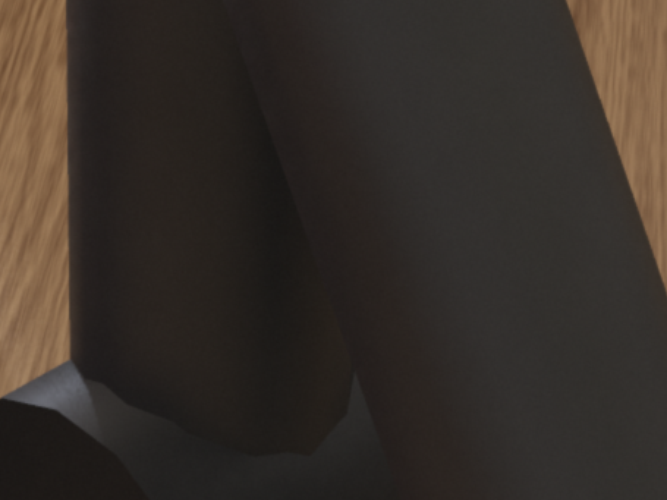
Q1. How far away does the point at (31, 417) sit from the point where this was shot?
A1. Around 92.2 centimetres.

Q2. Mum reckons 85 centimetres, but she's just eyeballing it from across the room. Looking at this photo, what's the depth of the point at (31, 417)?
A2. Around 92.2 centimetres.

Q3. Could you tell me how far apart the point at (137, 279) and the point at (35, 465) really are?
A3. Around 7 centimetres.

